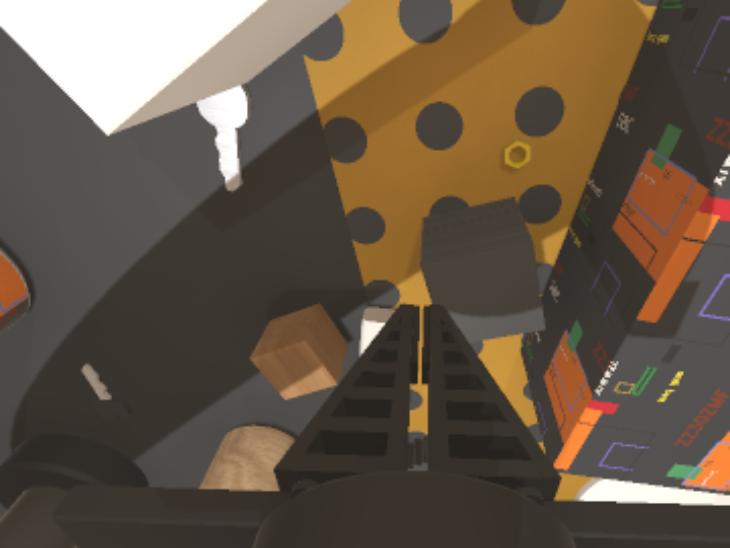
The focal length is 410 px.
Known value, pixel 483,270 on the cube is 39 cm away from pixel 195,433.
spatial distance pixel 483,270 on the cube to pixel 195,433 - 39 cm
